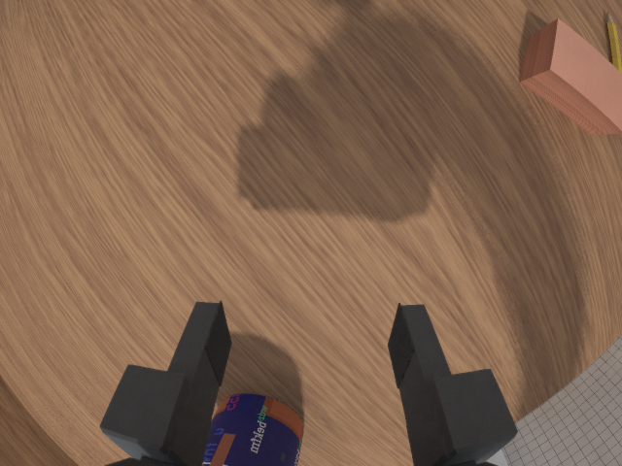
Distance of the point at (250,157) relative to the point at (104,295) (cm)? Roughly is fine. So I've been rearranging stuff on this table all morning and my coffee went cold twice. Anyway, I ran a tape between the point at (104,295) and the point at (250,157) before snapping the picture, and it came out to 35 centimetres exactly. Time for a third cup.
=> 35 centimetres
